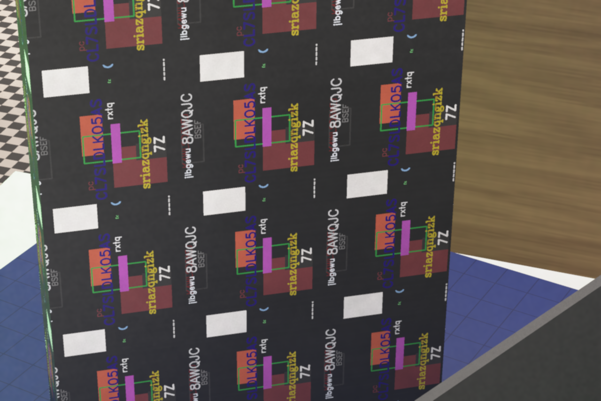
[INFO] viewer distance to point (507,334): 948 mm
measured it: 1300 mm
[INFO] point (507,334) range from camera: 1300 mm
